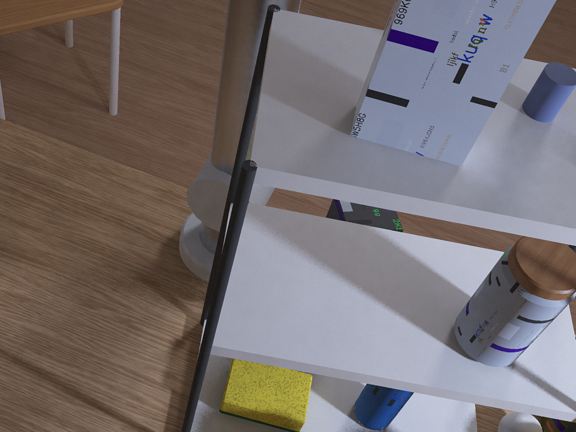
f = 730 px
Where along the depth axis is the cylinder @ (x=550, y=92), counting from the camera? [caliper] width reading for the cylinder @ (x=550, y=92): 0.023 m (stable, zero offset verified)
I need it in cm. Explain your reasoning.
True size = 2.3 cm, as given
Opposite edges: (535, 82), (565, 102)
Size in the image = √((565 − 535)² + (102 − 82)²) = 36 px
Distance = focal length × true size / size in the image = 730 × 2.3 / 36 = 46.6 cm
